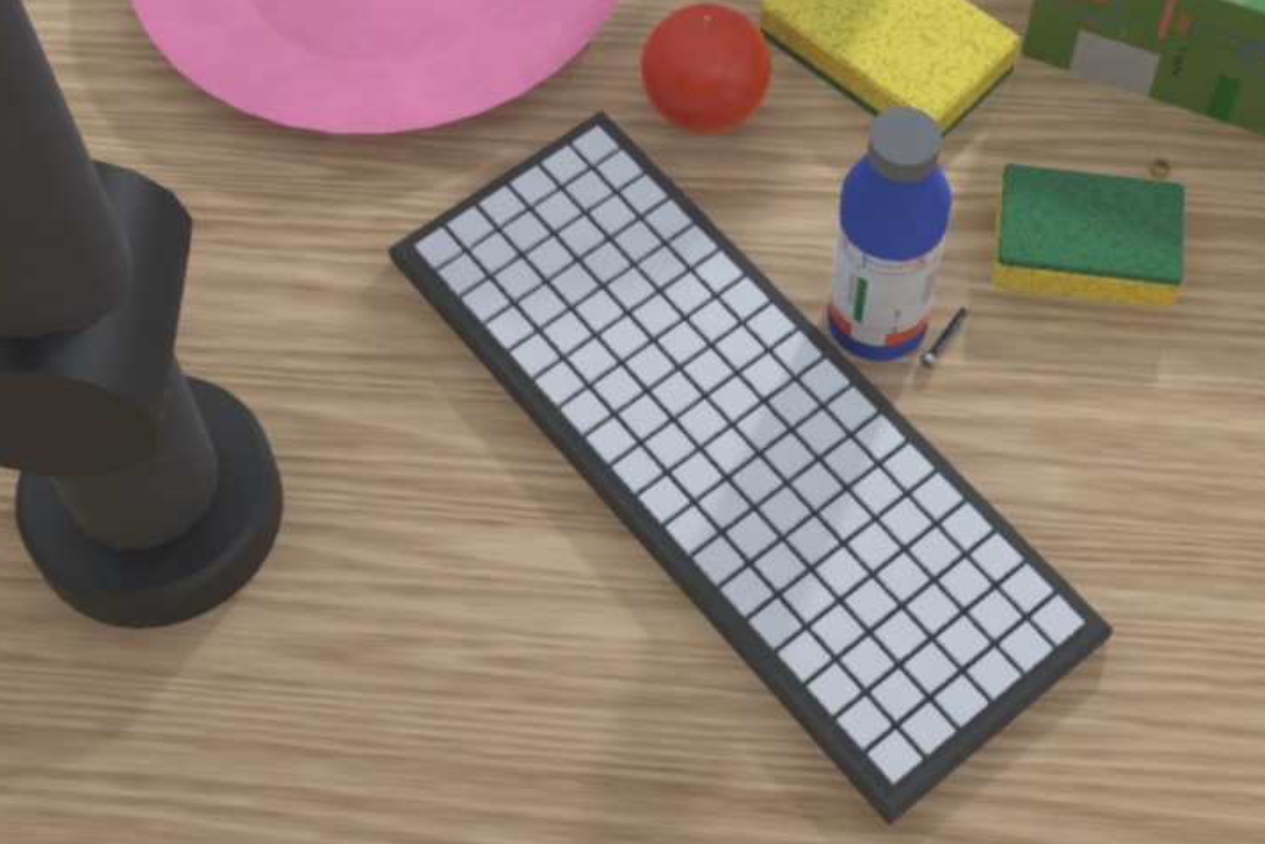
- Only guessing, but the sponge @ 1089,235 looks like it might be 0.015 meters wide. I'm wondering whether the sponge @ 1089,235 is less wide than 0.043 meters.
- No.
